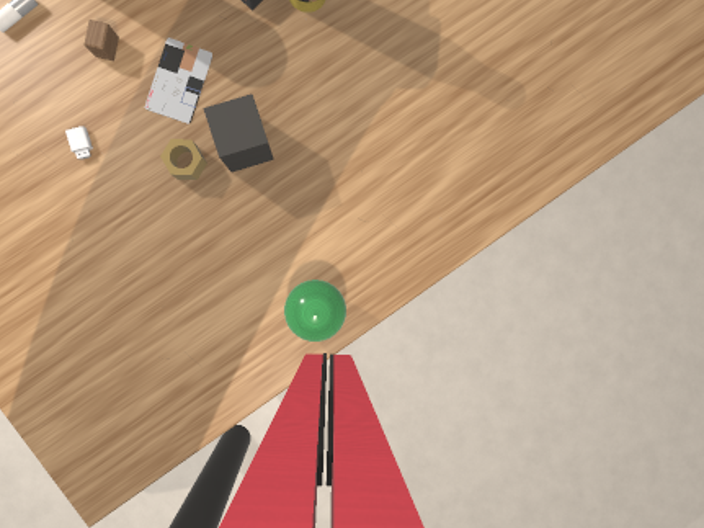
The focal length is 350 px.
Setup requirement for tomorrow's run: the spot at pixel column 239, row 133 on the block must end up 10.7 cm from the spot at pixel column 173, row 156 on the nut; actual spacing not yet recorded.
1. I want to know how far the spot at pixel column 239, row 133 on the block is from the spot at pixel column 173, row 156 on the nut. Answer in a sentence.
I'd say 9.1 cm.
